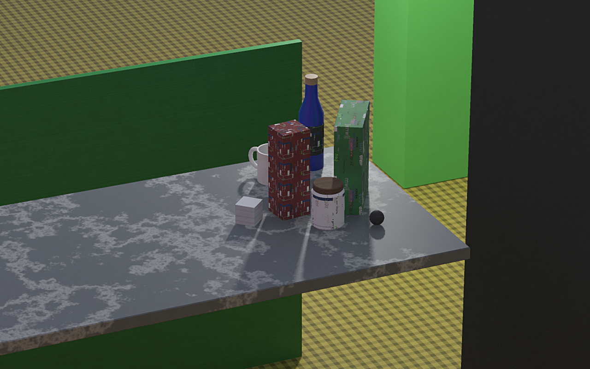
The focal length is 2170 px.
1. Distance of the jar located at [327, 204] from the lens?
around 484cm
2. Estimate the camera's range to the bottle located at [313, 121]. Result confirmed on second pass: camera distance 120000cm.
About 512cm, going by the photo. Is 120000cm a typo?
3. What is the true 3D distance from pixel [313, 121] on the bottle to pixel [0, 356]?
around 106cm
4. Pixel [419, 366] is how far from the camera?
around 585cm
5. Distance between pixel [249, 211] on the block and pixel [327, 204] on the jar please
around 18cm
